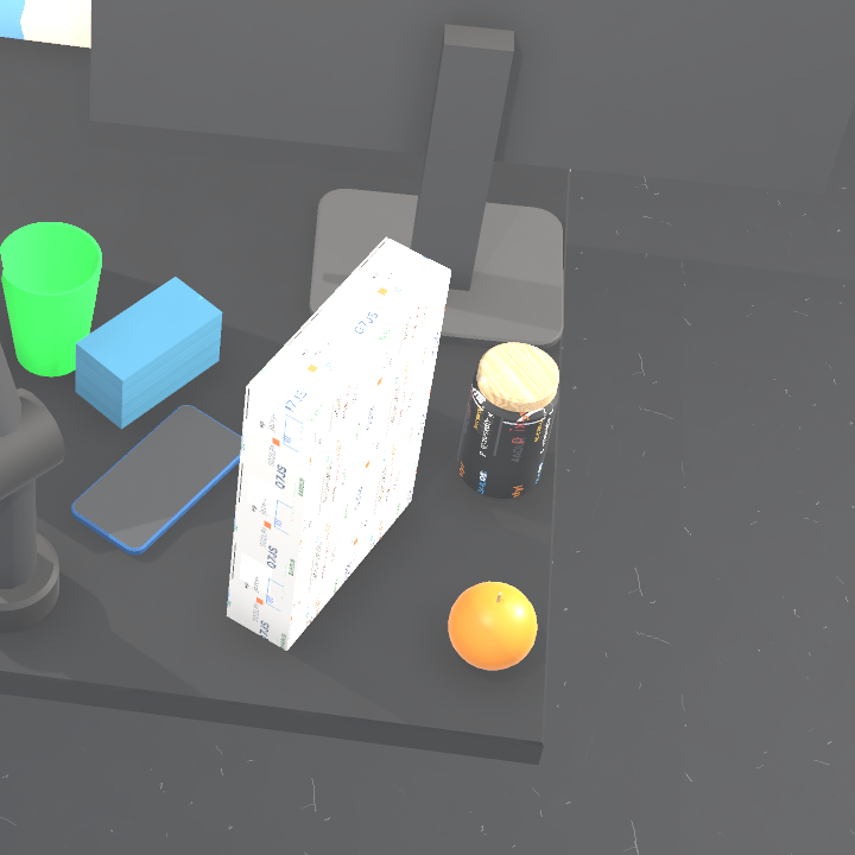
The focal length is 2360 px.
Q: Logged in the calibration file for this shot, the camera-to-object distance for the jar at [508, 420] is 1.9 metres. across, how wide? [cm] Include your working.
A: Distance from the camera = 190.0 cm (from the question)
Edges: (466, 410), (549, 430)
Size in pixels = sqrt((549 - 466)^2 + (430 - 410)^2) = 85 px
Actual size = distance from the camera * size in pixels / focal length = 190.0 * 85 / 2360 = 6.8 cm
